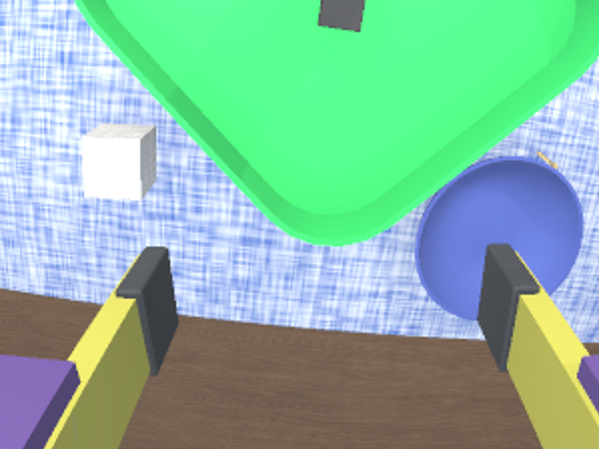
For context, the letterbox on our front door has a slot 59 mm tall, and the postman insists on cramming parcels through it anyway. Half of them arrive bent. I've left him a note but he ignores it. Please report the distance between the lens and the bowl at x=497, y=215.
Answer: That's 416 mm.
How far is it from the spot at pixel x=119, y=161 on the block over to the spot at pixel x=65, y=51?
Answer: The distance is about 101 mm.
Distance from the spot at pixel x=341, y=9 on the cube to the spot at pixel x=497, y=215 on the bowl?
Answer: About 206 mm.
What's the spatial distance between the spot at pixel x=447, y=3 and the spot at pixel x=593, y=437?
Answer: 355 mm
